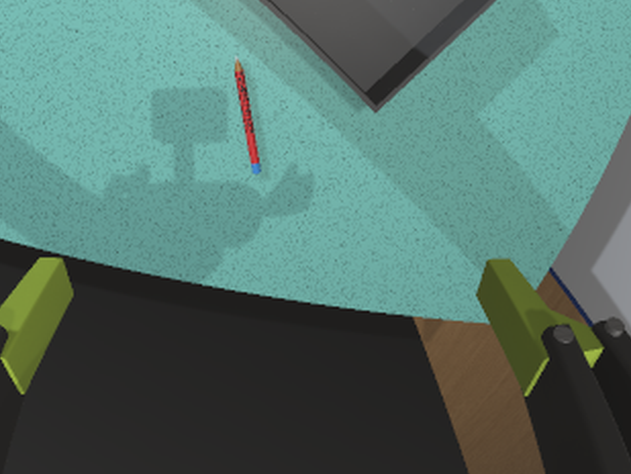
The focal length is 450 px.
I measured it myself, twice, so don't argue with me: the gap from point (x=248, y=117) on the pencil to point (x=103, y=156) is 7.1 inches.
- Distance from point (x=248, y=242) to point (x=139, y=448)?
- It comes to 15.2 inches.
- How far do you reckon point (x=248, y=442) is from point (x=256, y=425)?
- 1.5 inches
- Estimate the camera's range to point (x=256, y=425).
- That's 29.3 inches.
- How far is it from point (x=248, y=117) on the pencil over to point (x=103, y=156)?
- I get 7.1 inches.
